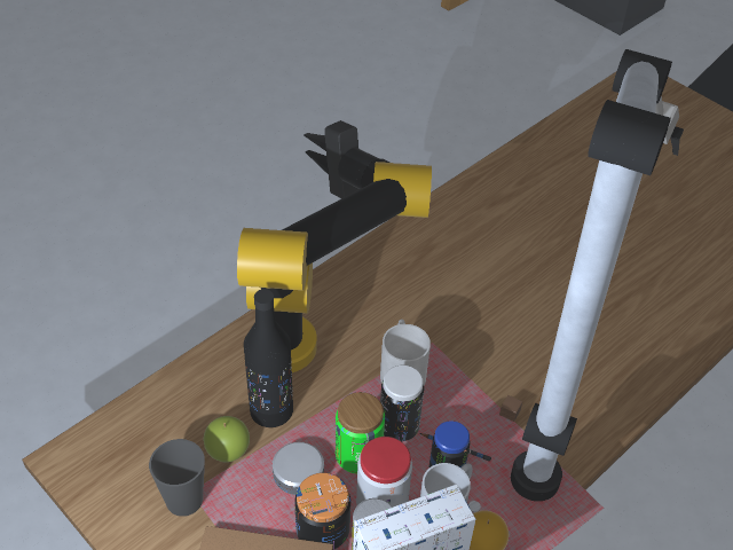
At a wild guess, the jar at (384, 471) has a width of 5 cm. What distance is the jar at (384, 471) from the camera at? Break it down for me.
Physical size: about 8.1 cm
Edges: (357, 470), (410, 472)
Size in the image = sqrt((410 - 357)^2 + (472 - 470)^2) = 53 px
Focal length: about 1000 px
Depth = focal length * physical size / size in the image = 1000 * 8.1 / 53 = 152.8 cm
